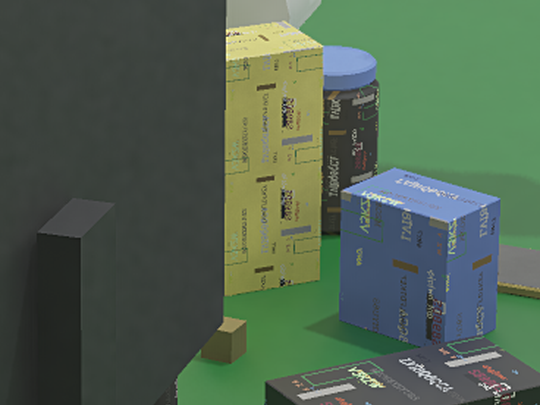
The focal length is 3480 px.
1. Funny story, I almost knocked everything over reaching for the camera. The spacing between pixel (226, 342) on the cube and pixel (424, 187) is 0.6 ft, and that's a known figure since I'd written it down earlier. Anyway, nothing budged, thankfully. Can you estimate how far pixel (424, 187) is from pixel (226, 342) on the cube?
0.6 ft
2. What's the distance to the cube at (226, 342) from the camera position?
Around 7.9 ft
